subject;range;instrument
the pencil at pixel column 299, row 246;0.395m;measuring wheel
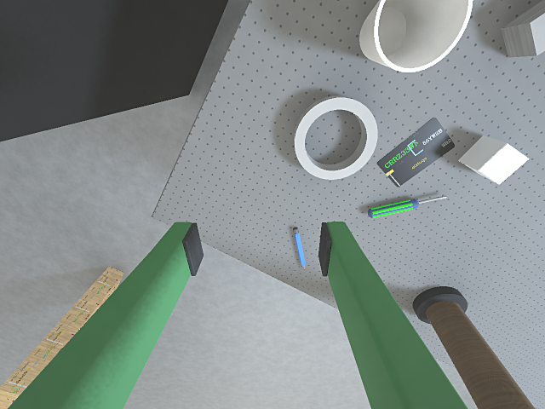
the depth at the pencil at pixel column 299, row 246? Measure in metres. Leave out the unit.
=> 0.395
